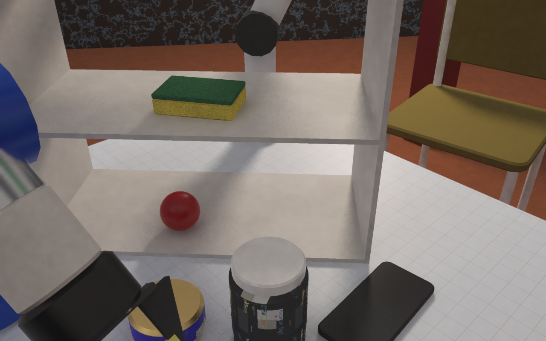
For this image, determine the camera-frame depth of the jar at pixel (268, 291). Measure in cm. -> 46.8 cm.
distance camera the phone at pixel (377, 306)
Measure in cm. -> 58.2 cm.
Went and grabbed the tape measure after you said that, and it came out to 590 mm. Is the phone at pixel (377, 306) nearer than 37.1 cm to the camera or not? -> No.
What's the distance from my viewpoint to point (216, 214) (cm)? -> 75.1 cm.
